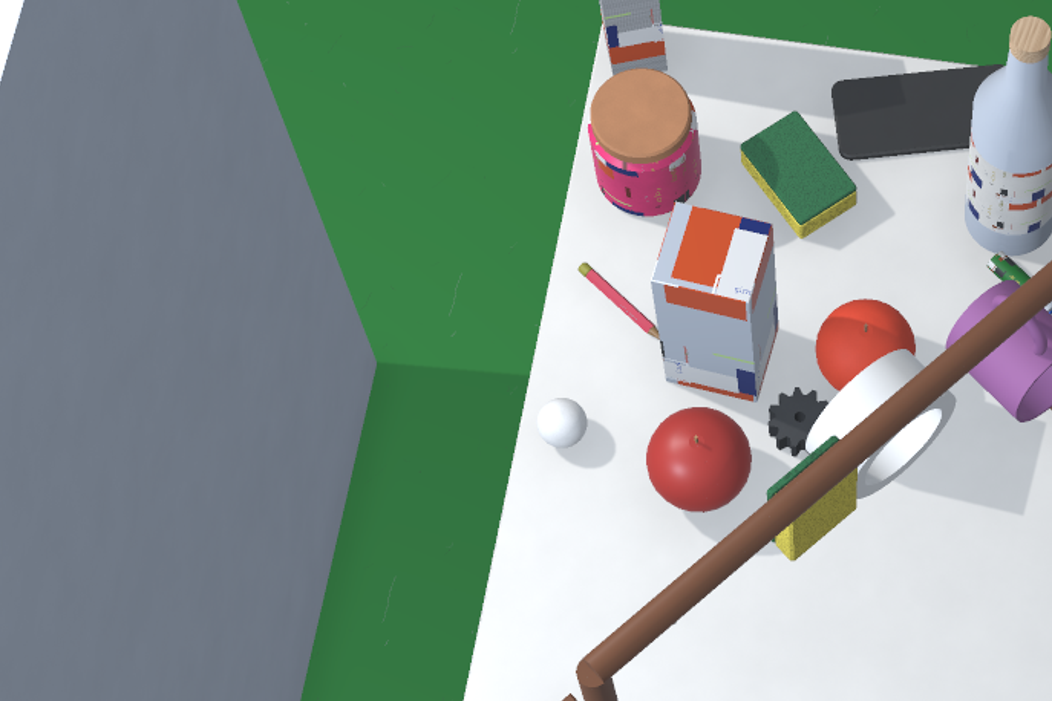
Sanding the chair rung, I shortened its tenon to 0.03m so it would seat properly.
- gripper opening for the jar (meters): 0.08
